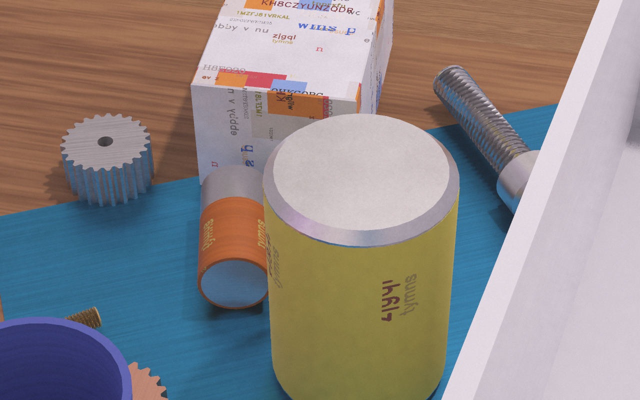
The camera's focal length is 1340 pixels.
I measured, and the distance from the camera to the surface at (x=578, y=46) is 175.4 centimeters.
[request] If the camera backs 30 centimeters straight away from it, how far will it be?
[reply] 205.4 centimeters
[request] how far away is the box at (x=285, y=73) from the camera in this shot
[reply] 55.7 centimeters
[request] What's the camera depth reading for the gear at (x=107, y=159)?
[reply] 57.4 centimeters
